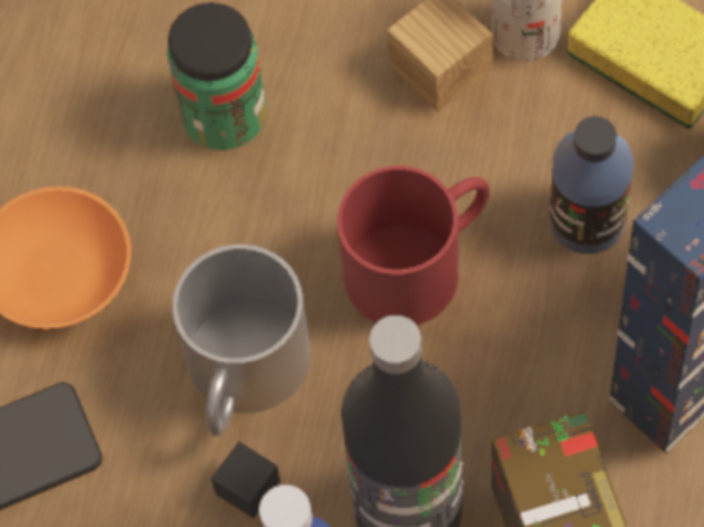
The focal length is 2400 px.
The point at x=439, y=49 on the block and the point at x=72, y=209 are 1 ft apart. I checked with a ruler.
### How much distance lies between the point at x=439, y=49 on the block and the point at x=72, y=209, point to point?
From the point at x=439, y=49 on the block to the point at x=72, y=209 it is 1 ft.

